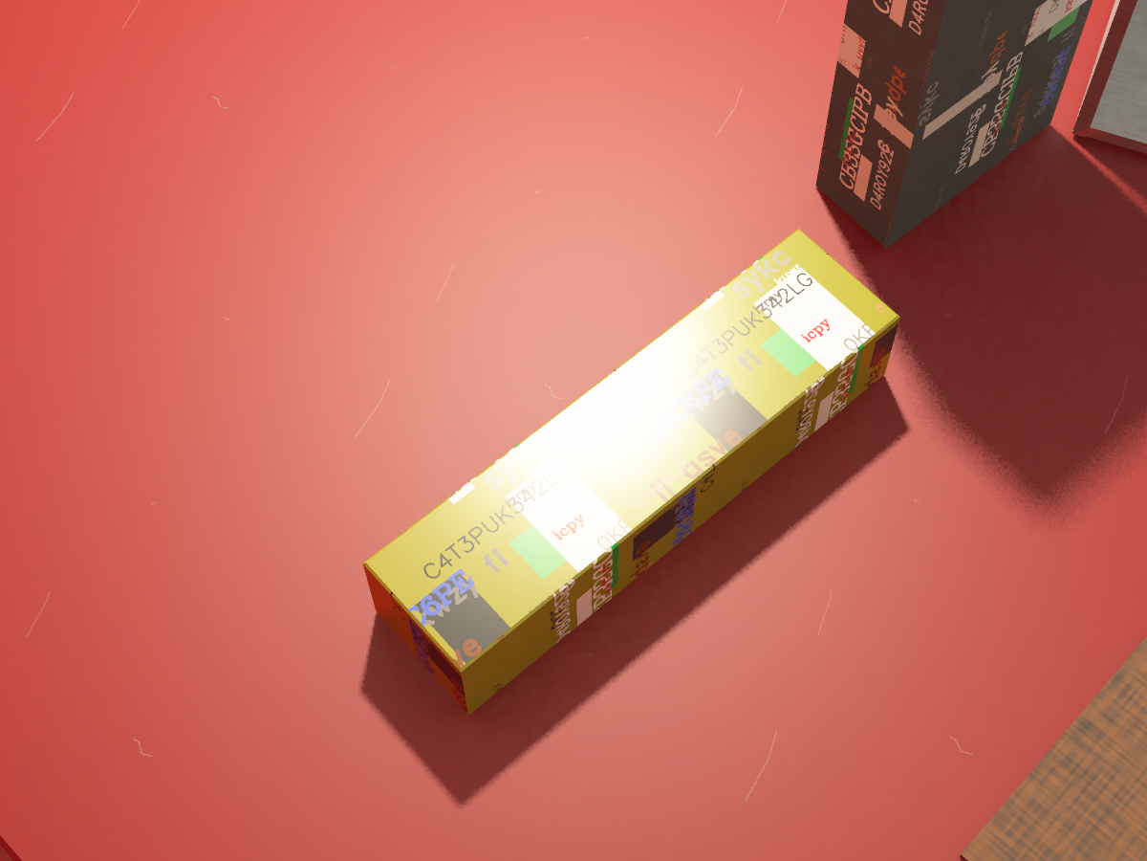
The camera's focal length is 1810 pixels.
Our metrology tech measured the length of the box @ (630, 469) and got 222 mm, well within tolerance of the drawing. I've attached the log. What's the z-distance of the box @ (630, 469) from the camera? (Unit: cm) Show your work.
True span ≈ 22.2 cm (from the question)
Endpoints: (407, 646), (855, 279)
Apparent span = sqrt((855 - 407)^2 + (646 - 279)^2) = 579 px
Depth = focal length * true span / apparent span = 1810 * 22.2 / 579 = 69.4 cm
